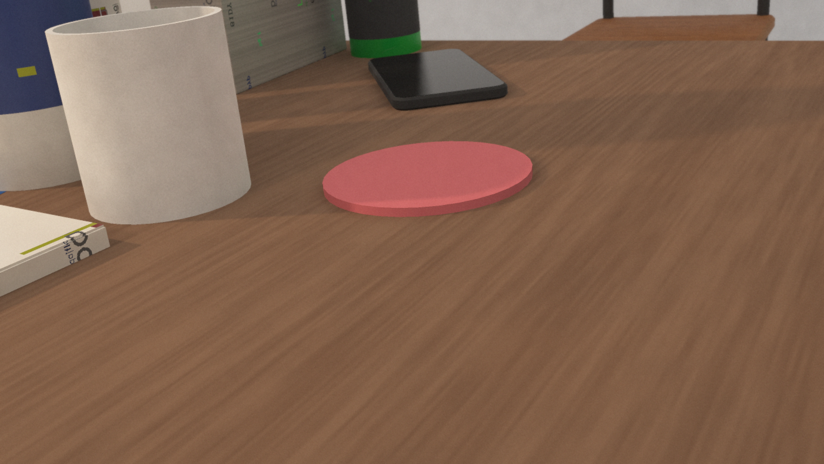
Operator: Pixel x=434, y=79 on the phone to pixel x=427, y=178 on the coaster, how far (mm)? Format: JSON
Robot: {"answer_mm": 194}
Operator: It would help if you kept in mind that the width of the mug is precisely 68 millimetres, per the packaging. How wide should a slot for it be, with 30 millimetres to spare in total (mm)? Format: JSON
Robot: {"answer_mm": 98}
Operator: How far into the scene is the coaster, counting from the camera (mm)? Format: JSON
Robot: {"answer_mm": 360}
